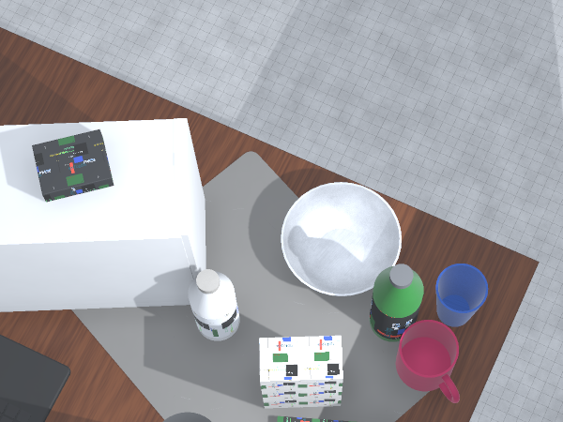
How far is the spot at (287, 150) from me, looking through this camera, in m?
2.65 meters
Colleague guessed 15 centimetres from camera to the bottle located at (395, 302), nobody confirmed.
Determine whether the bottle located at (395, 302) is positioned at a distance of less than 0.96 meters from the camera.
no
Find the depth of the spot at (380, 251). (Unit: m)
1.89 meters
